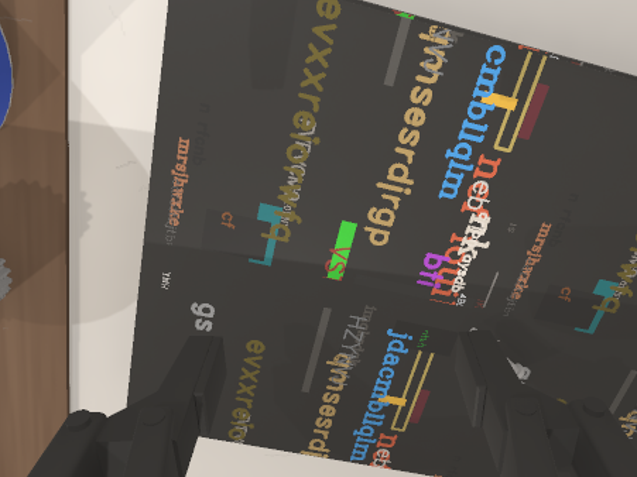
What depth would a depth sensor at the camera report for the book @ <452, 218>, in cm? 16.6
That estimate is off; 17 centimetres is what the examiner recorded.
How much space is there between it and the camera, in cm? 17
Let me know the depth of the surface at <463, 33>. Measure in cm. 14.5
